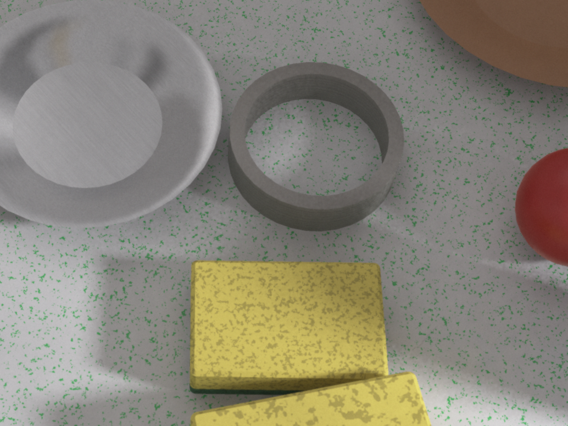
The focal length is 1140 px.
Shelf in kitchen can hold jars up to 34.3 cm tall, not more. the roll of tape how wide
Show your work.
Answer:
Depth: about 59.8 cm
Endpoints: (230, 119), (396, 173)
Size in the image = sqrt((396 - 230)^2 + (173 - 119)^2) = 175 px
Physical size = depth * size in the image / focal length = 59.8 * 175 / 1140 = 9.2 cm
